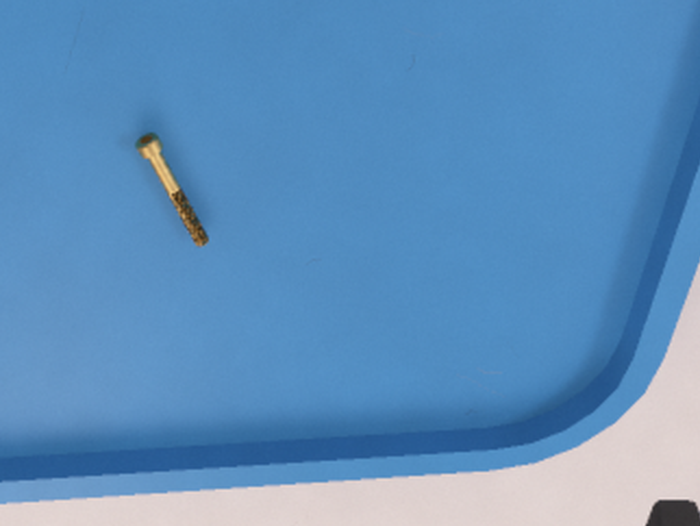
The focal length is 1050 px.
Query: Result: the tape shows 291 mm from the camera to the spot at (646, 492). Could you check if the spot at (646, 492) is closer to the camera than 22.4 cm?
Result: nope
